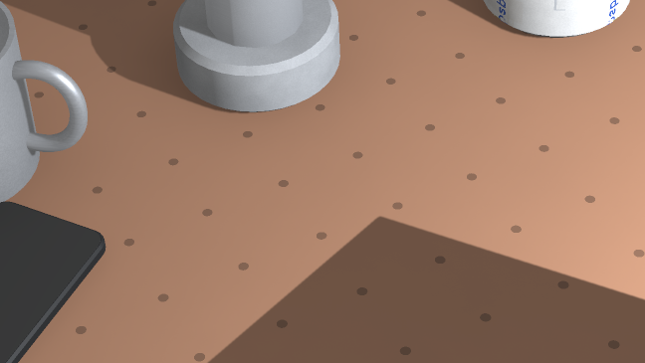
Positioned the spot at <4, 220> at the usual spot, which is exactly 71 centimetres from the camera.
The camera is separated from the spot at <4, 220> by 71 centimetres.
